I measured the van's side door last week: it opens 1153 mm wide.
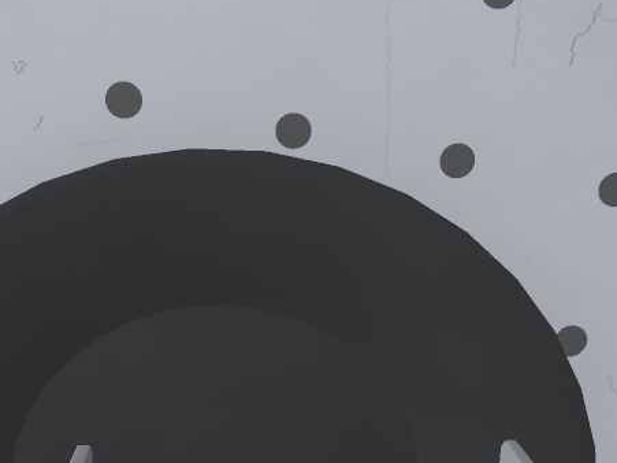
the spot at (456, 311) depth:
181 mm
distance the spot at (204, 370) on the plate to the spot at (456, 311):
58 mm
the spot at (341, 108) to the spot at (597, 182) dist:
61 mm
